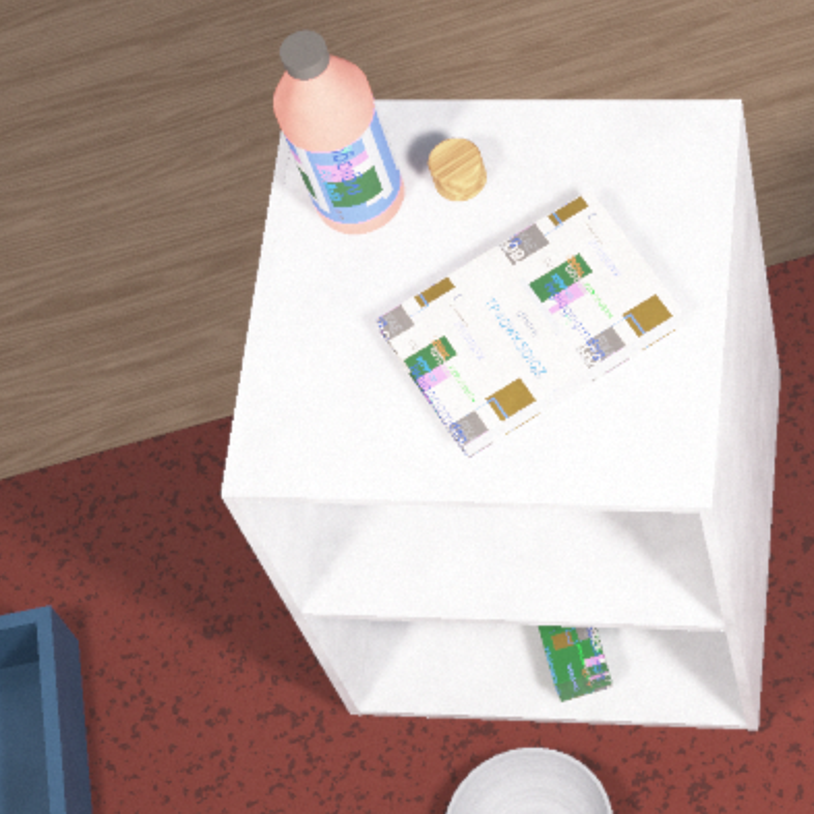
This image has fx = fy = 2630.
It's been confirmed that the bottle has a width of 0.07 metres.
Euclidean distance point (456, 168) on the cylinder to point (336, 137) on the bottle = 0.13 metres
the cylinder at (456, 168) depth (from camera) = 2.01 metres
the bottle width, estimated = 0.07 metres
